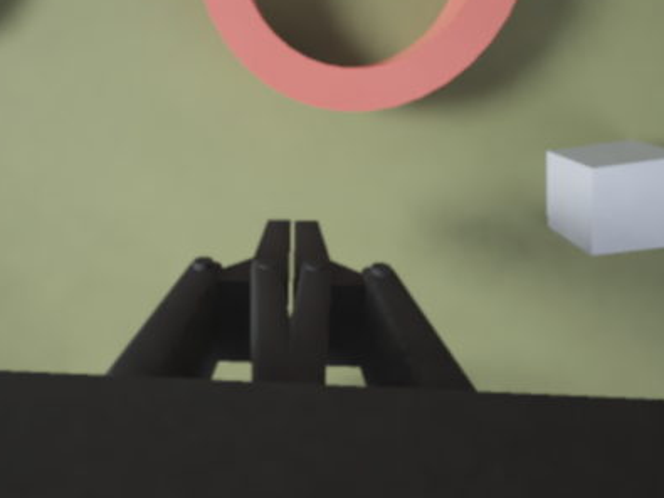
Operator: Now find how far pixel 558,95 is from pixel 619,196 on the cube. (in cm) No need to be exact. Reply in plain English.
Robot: ~4 centimeters
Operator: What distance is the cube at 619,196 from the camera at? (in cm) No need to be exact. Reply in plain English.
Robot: About 17 centimeters from the camera.
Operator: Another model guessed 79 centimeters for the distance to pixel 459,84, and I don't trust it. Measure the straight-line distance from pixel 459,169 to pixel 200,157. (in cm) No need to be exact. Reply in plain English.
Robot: Approximately 10 centimeters.
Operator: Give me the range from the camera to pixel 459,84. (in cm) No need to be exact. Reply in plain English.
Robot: Depth: 18 centimeters.
